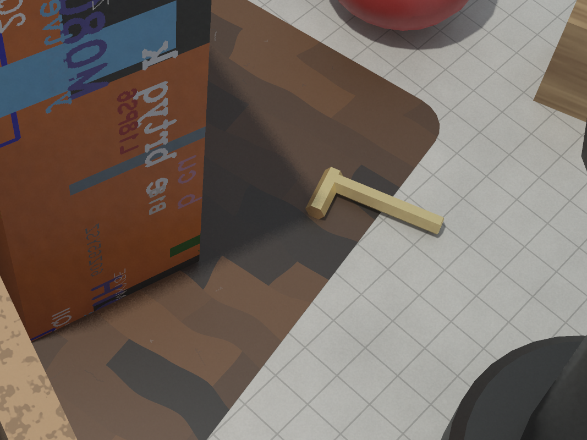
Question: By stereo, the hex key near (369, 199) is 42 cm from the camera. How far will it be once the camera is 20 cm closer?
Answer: 22 cm.

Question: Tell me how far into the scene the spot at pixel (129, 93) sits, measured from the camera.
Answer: 30.4 cm.

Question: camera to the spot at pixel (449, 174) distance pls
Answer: 43.7 cm.

